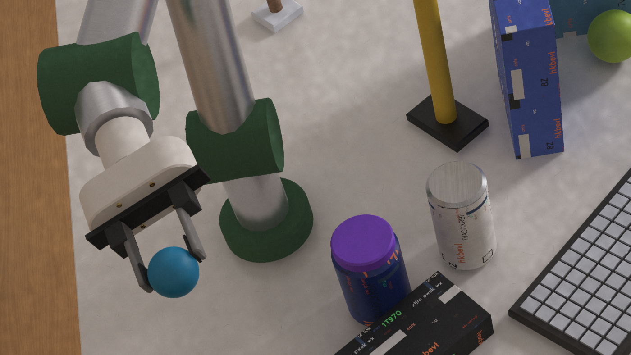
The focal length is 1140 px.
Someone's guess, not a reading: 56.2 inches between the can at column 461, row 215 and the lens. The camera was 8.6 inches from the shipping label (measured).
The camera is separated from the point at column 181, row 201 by 38.1 inches.
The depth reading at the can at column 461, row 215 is 48.1 inches.
